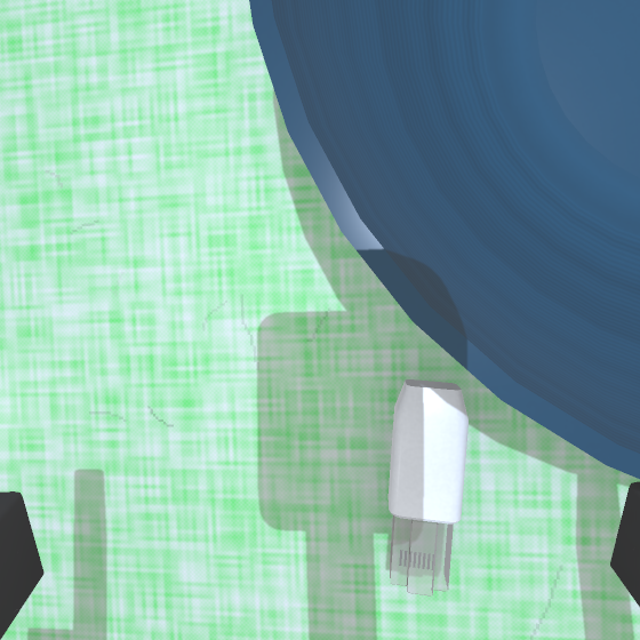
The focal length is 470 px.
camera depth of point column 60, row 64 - 110 millimetres
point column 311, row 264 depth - 104 millimetres
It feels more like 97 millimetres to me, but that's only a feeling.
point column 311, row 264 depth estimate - 104 millimetres
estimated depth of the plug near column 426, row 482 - 91 millimetres
